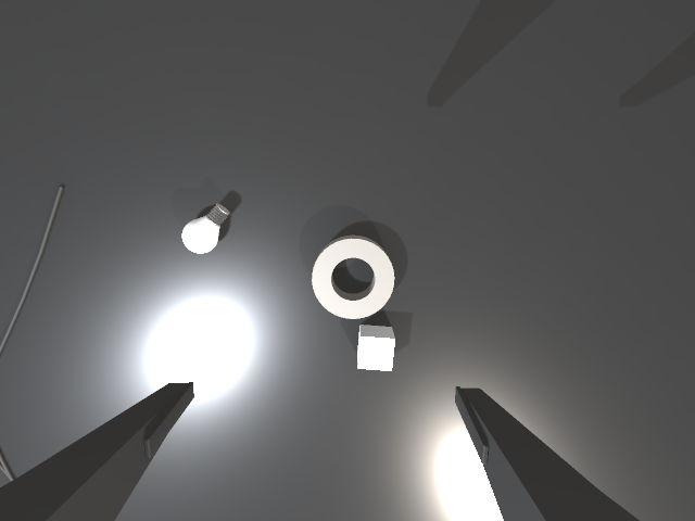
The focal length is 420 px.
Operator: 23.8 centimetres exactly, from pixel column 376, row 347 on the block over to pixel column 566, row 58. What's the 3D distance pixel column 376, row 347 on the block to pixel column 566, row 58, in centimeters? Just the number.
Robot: 23.8
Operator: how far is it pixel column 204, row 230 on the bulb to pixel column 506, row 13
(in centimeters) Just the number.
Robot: 25
